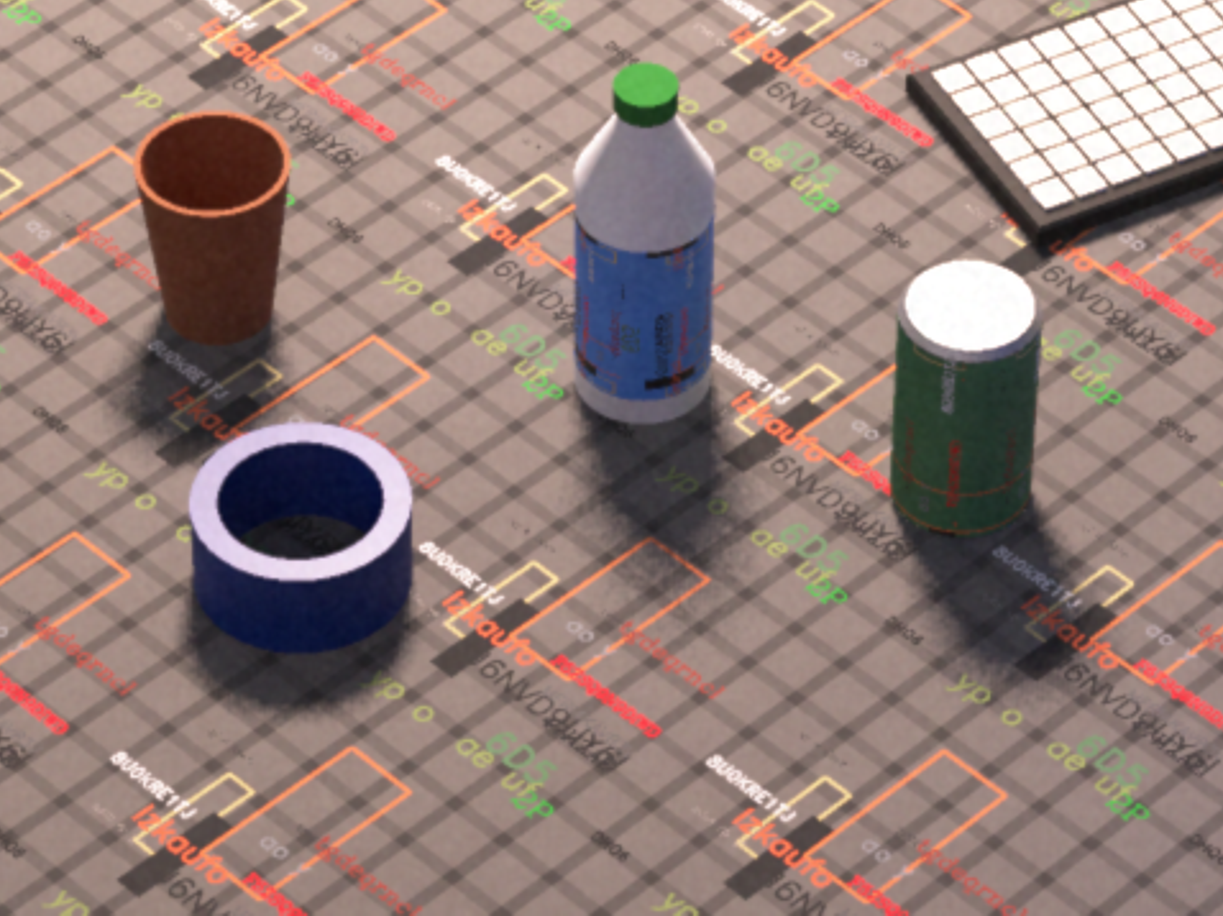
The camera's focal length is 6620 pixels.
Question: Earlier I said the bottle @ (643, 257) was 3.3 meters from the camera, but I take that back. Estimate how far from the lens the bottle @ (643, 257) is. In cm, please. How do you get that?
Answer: Physical size: about 6.4 cm
Edge pixels: (574, 244), (712, 244)
Apparent size = 712 - 574 = 138 px
Depth = focal length * physical size / apparent size = 6620 * 6.4 / 138 = 307.0 cm
